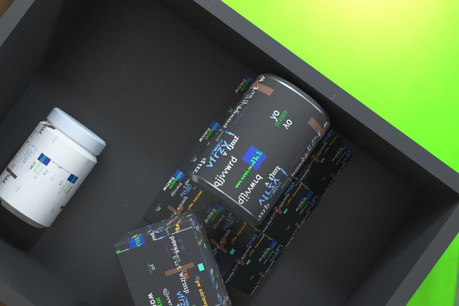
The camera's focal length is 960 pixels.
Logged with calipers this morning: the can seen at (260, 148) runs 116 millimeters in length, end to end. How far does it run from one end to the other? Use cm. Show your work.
Actual size ≈ 11.6 cm (from the question)
Answer: 11.6 cm
